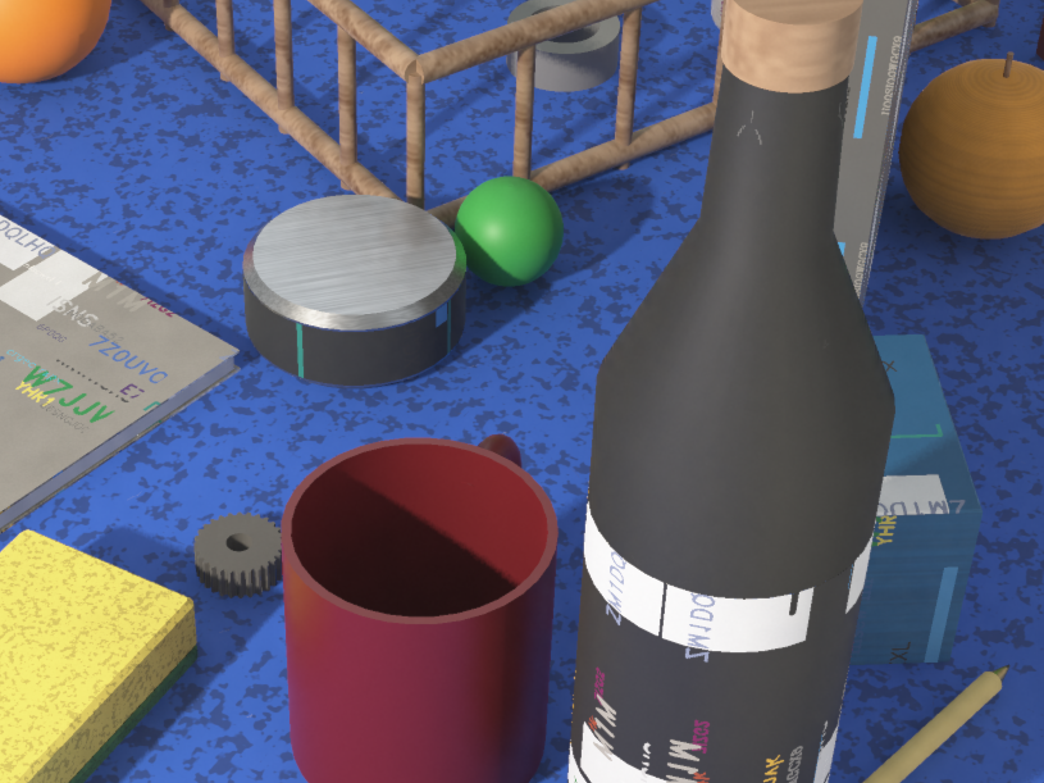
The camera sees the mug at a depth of 707 mm.
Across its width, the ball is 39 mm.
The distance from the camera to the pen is 763 mm.
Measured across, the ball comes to 39 mm.
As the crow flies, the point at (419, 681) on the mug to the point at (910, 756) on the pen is 168 mm.
